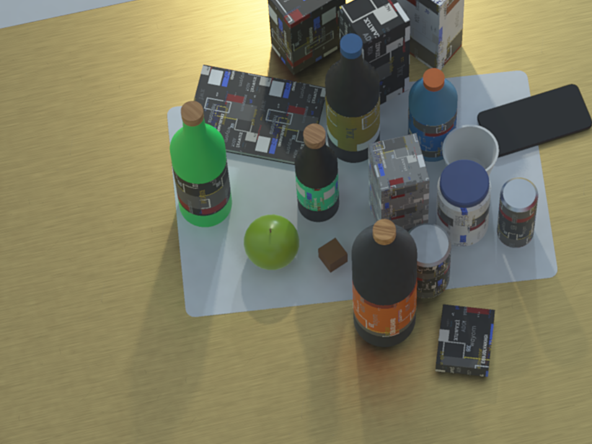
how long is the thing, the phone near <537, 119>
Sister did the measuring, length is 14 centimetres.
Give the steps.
Real span = 14.0 cm (as stated)
There's nothing to calculate: the length is 14.0 cm.
